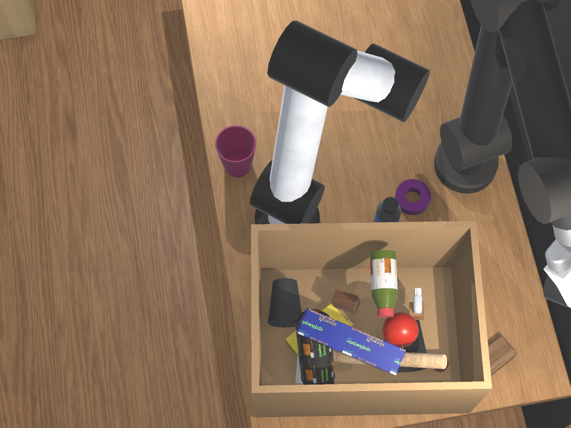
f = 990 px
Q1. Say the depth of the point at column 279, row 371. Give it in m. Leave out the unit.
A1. 1.88

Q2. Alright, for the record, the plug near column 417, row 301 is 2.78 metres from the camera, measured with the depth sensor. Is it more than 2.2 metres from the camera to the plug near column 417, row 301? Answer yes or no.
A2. Yes

